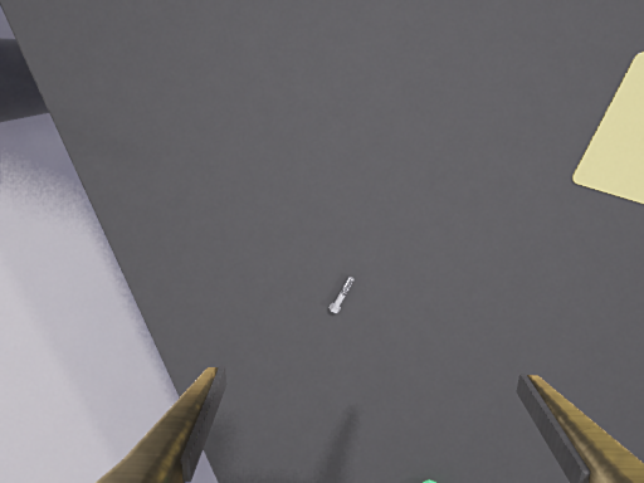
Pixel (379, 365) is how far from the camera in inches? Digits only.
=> 9.2
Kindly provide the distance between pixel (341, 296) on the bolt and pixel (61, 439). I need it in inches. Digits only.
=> 17
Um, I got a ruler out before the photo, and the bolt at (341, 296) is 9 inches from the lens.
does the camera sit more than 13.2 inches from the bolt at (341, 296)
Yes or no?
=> No.
